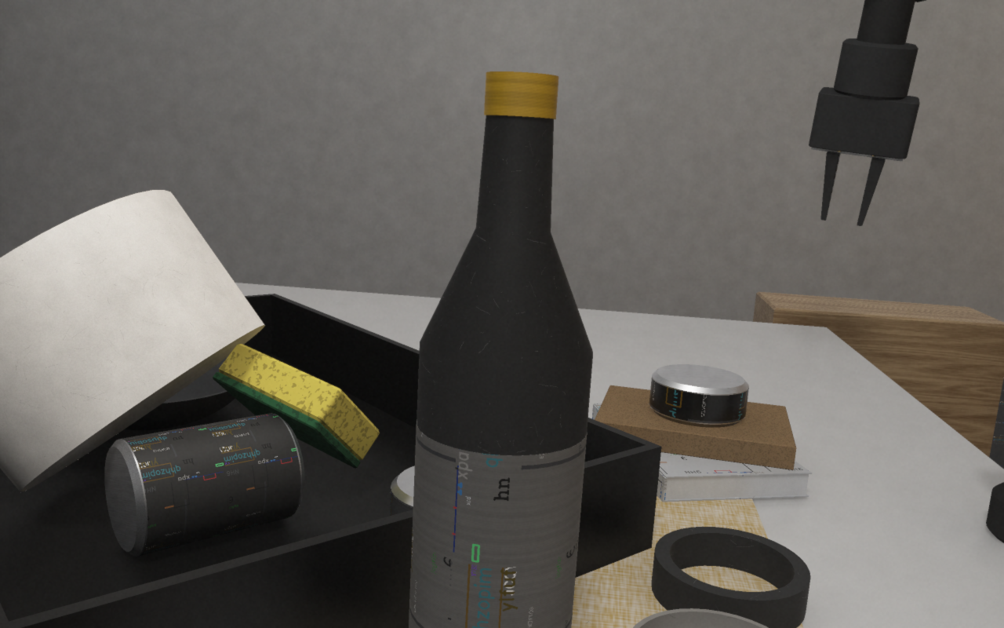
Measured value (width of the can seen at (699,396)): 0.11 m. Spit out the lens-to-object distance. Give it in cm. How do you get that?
Actual span = 11.0 cm (as stated)
Endpoints: (650, 390), (746, 401)
Apparent span = sqrt((746 - 650)**2 + (401 - 390)**2) = 97 px
Focal length ~ 860 px
Distance from the camera = focal length * actual span / apparent span = 860 * 11.0 / 97 = 97.5 cm
